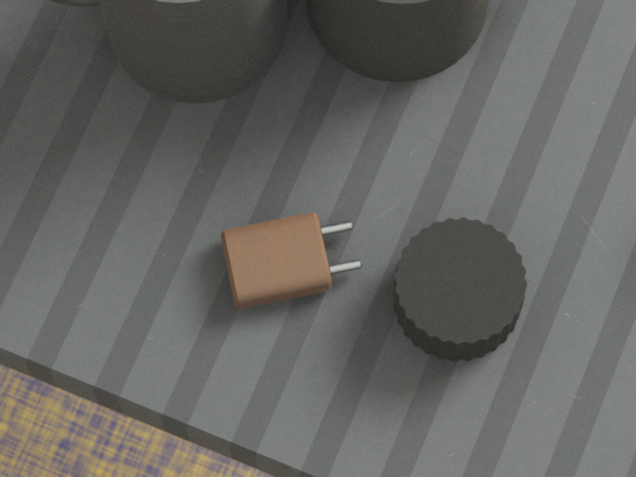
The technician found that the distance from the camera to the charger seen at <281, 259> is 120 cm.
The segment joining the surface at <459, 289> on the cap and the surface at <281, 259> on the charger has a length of 10.4 cm.
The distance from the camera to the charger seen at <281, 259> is 120 cm.
